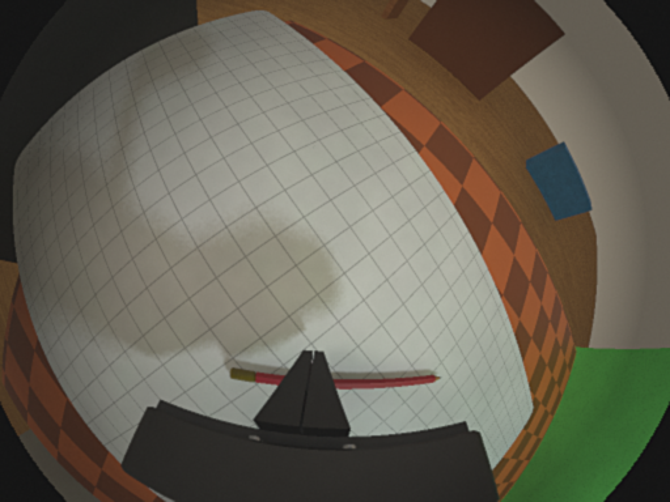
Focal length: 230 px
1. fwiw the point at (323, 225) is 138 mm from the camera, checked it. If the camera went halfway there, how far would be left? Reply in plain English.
That would be 69 mm.
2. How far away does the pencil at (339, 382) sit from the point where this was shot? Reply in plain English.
The depth is 120 mm.
